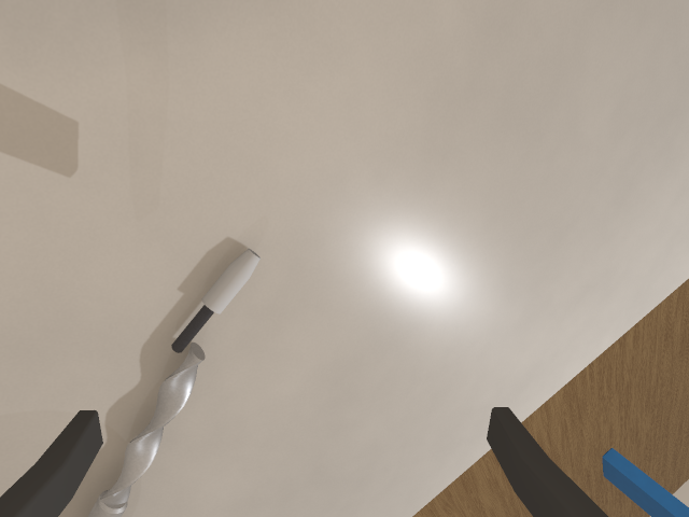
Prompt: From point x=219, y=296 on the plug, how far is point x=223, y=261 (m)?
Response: 0.011 m

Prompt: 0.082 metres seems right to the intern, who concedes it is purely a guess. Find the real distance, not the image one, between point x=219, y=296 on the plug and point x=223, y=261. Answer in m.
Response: 0.011 m

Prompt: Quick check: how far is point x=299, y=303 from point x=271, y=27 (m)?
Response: 0.089 m

